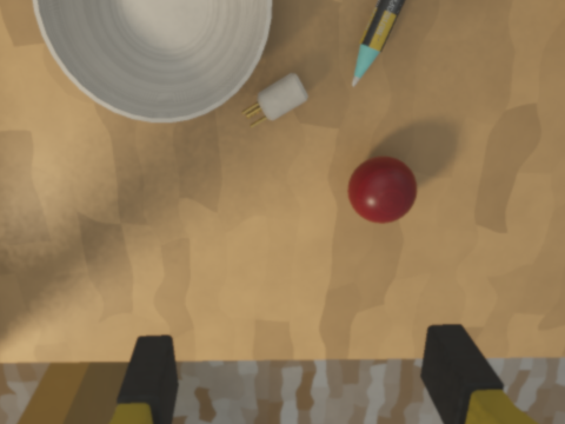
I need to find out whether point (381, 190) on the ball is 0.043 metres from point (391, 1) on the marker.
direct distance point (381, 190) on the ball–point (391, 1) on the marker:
0.138 metres
